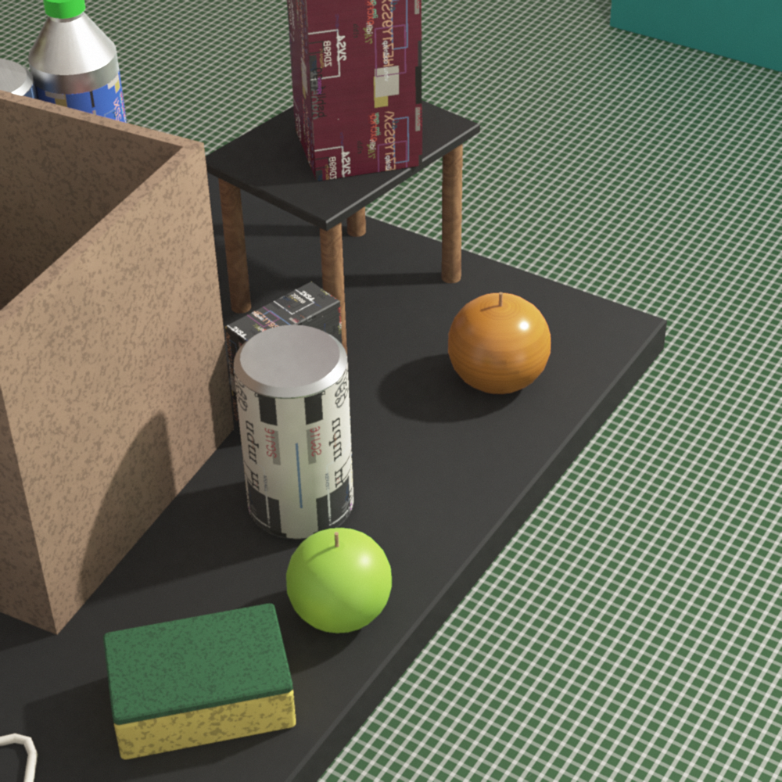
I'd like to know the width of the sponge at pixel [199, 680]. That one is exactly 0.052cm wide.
It looks closer to 9.5cm, so I'd double-check that 0.052cm.
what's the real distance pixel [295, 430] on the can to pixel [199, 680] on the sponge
Around 15.5cm, point to point.
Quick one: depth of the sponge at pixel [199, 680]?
85.6cm, roughly.
